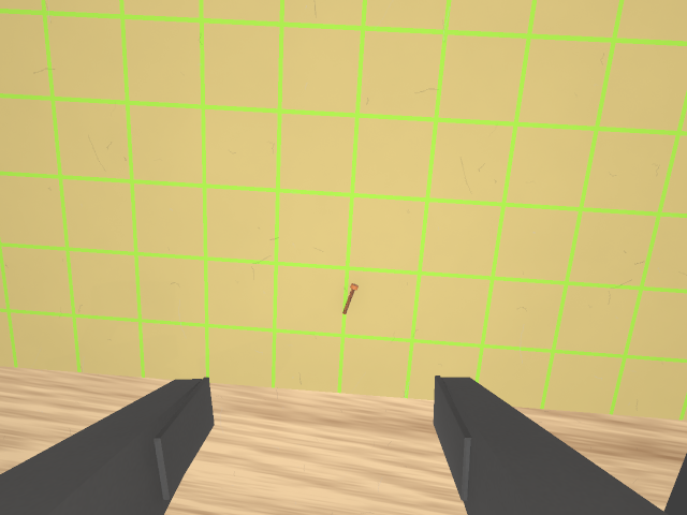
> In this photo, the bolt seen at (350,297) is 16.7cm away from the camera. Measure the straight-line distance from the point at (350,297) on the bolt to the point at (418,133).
9.1cm
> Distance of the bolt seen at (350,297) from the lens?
16.7cm
